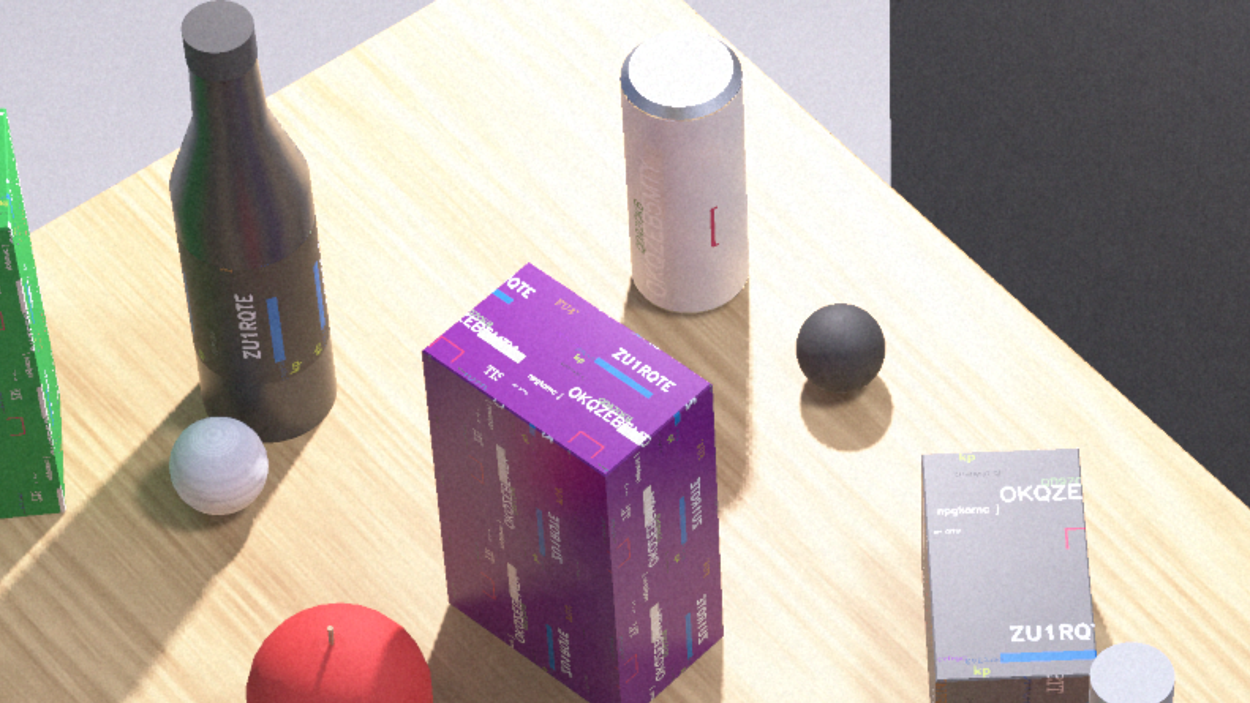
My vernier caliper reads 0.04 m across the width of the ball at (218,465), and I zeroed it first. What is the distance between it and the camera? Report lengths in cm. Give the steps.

Physical span = 4.0 cm (from the question)
Endpoints: (169, 466), (267, 466)
Span in pixels = 267 - 169 = 98 px
Focal length ≈ 5480 px
Depth = focal length * physical span / span in pixels = 5480 * 4.0 / 98 = 223.7 cm
